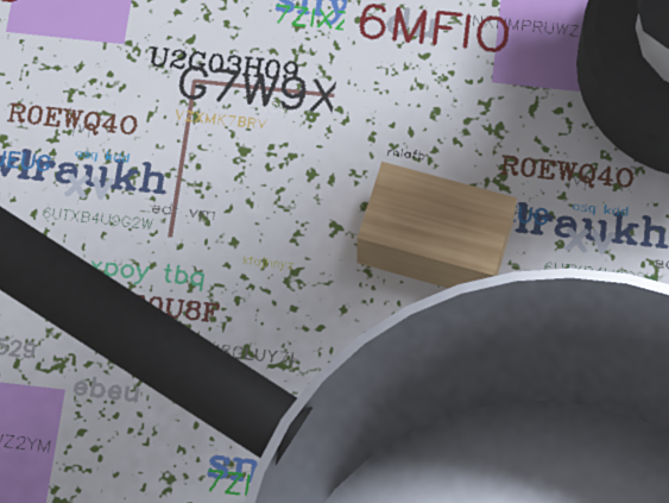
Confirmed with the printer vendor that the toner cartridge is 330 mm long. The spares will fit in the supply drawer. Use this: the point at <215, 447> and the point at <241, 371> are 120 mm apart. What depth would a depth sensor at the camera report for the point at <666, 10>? 774 mm
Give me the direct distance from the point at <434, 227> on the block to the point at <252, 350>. 79 mm
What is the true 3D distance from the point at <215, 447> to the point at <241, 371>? 120 mm
